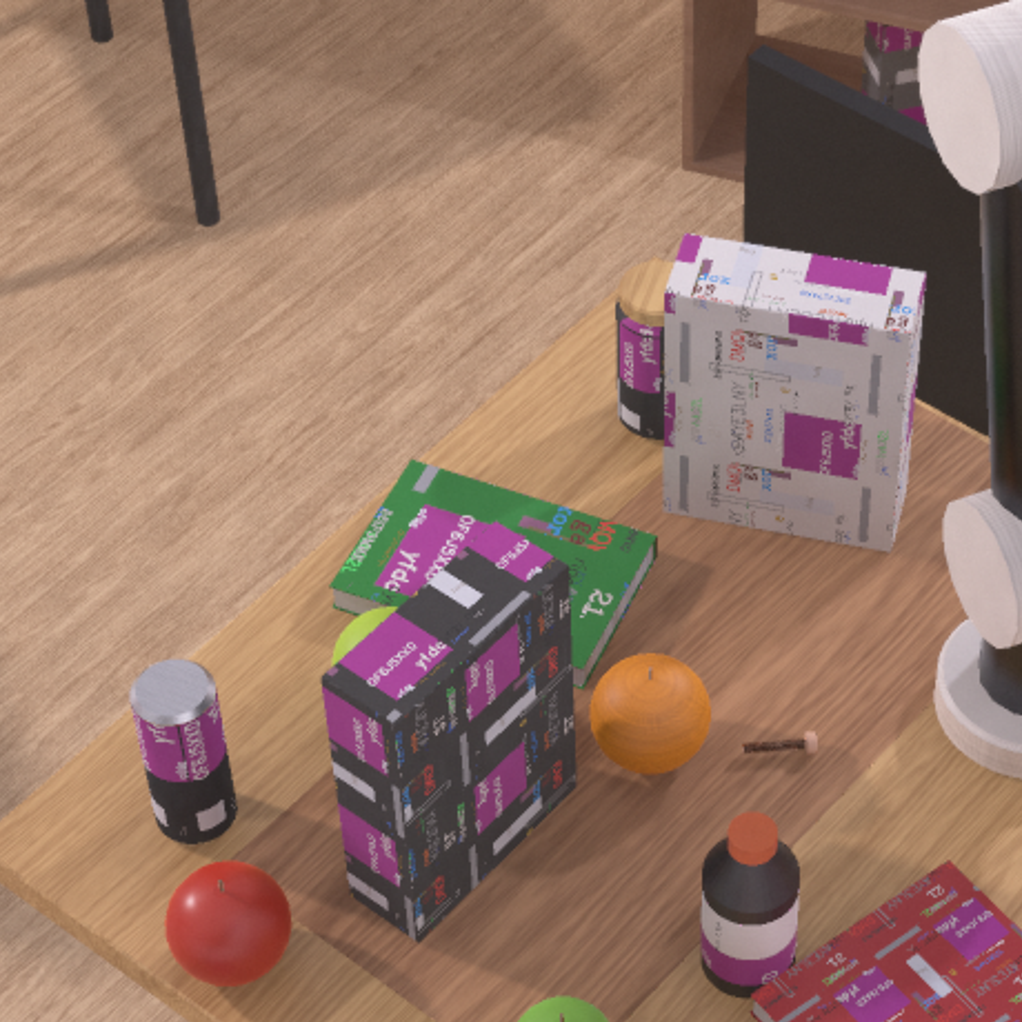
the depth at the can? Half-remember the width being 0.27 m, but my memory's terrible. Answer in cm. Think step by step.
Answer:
True size ≈ 5.2 cm
Endpoints: (142, 760), (225, 743)
Size in the image = √((225 − 142)² + (760 − 743)²) = 85 px
Focal length ≈ 2960 px
Depth = focal length × true size / size in the image = 2960 × 5.2 / 85 = 181.1 cm
